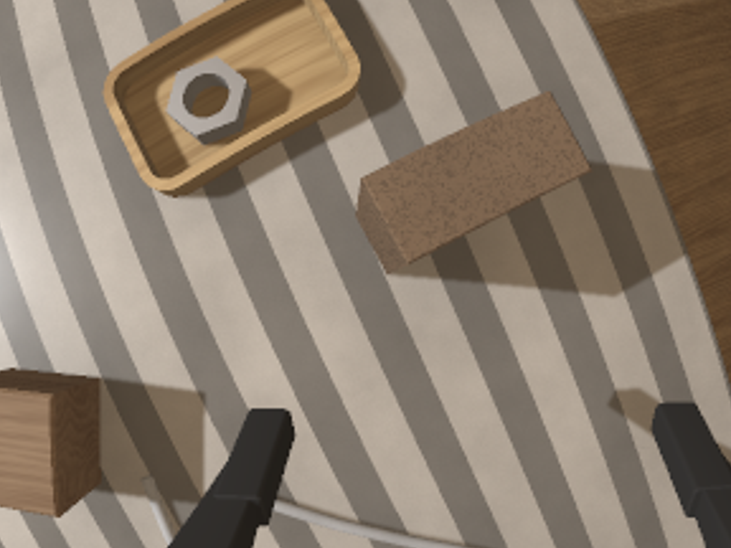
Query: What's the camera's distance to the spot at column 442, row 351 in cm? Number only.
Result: 26.3
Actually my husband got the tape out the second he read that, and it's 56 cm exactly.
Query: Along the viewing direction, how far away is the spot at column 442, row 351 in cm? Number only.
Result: 56
